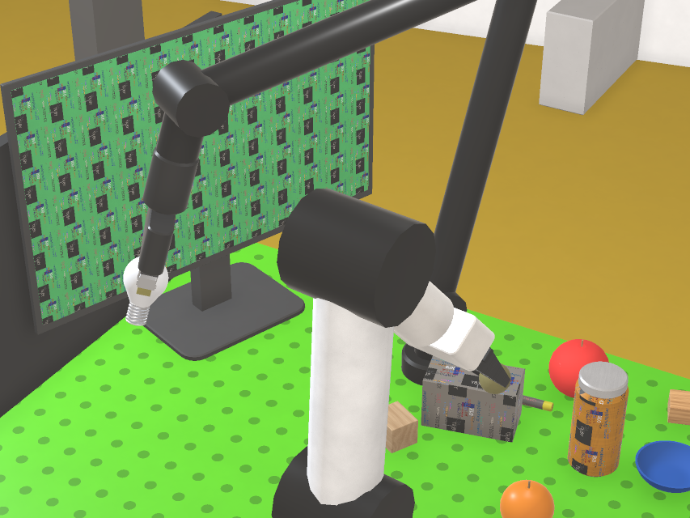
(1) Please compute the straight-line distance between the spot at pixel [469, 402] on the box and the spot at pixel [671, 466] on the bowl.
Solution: 0.27 m.
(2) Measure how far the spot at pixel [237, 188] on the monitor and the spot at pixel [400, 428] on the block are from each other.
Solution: 0.44 m.
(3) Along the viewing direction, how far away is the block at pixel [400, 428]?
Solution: 1.84 m.
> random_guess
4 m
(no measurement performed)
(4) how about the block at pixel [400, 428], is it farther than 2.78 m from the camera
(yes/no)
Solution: No.
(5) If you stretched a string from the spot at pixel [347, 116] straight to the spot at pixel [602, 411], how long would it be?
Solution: 0.63 m.
